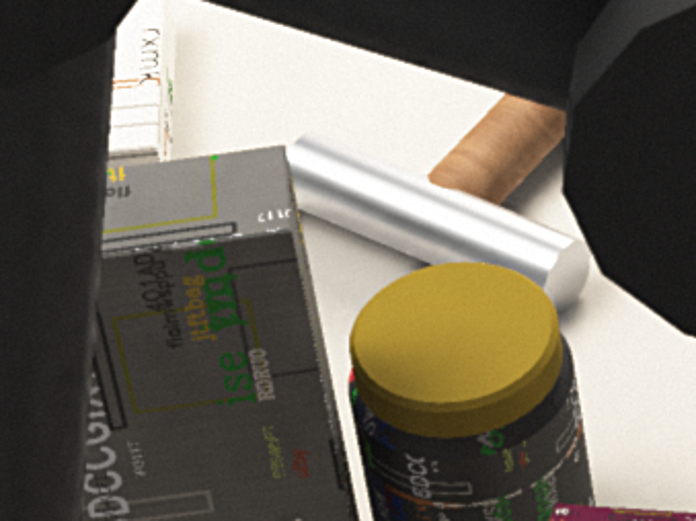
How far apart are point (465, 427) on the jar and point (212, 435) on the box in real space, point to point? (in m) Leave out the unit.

0.076

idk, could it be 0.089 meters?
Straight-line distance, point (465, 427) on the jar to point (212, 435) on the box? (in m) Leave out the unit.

0.076

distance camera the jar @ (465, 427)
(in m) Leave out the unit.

1.476

